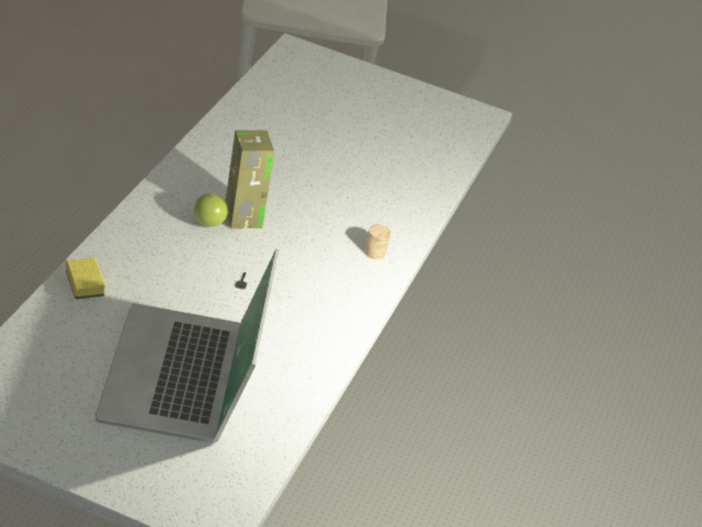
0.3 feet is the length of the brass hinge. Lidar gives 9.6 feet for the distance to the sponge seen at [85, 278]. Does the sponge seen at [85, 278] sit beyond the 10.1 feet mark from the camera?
no

